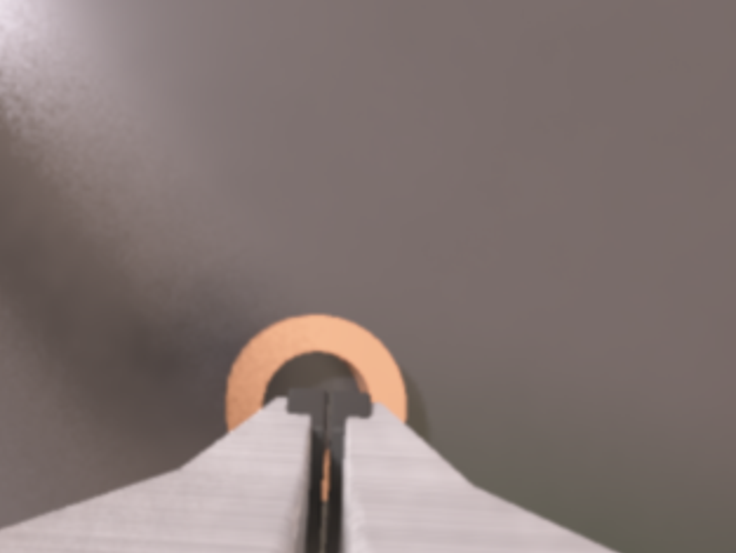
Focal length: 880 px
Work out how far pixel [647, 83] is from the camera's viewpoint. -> around 30.2 centimetres
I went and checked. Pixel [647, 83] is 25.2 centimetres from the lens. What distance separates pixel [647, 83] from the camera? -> 25.2 centimetres
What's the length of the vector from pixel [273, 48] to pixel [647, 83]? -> around 10.6 centimetres
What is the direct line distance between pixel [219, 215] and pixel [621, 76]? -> around 12 centimetres
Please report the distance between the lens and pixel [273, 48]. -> around 23.3 centimetres
